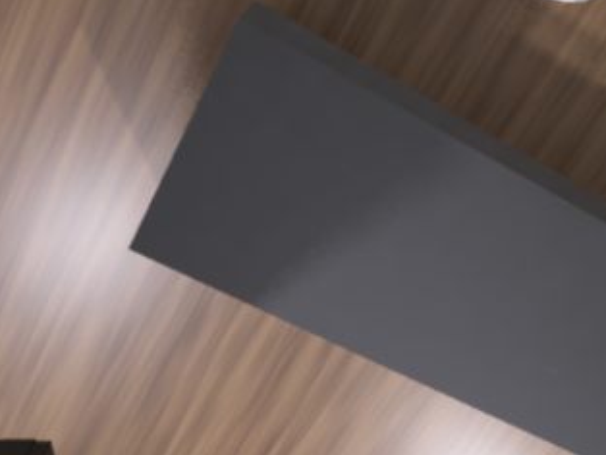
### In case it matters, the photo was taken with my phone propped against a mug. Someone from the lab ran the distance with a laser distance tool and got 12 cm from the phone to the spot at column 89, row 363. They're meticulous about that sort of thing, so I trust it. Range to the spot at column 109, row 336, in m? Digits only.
0.118

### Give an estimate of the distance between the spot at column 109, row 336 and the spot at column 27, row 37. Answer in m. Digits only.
0.048

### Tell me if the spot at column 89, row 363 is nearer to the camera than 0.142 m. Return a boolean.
true

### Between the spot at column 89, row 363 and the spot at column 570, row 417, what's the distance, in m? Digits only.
0.077

